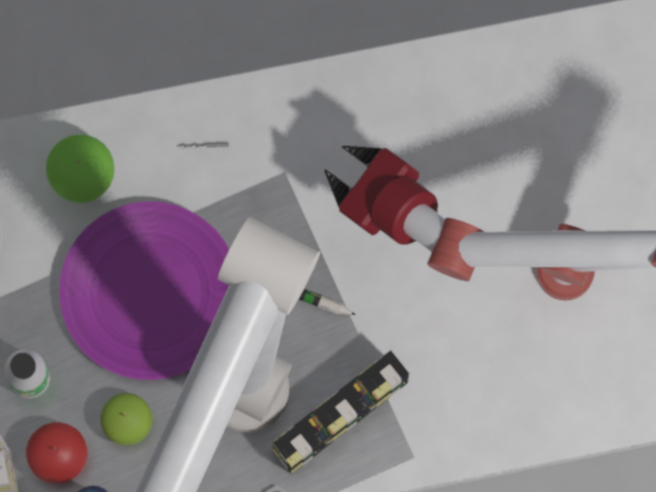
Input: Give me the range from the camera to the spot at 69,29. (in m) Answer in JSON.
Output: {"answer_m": 5.9}
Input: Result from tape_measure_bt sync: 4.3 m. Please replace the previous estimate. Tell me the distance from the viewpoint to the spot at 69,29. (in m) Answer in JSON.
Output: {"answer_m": 4.3}
